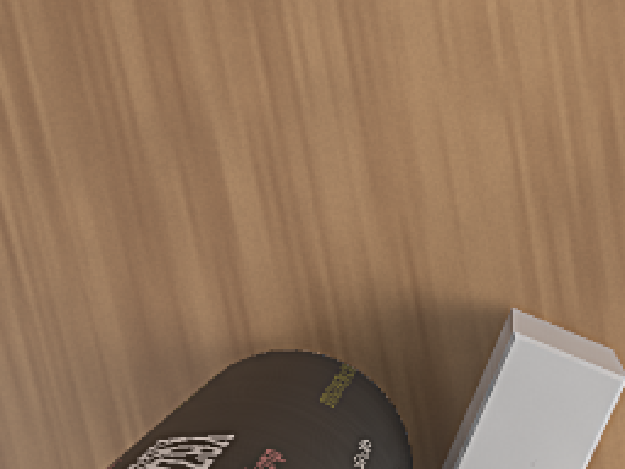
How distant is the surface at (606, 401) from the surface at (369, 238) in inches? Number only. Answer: 2.5
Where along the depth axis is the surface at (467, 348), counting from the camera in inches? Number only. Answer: 8.3
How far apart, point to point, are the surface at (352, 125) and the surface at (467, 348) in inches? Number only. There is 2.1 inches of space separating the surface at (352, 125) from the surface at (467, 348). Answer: 2.1
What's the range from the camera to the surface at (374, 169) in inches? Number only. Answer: 8.2
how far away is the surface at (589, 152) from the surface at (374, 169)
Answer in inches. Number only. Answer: 1.8
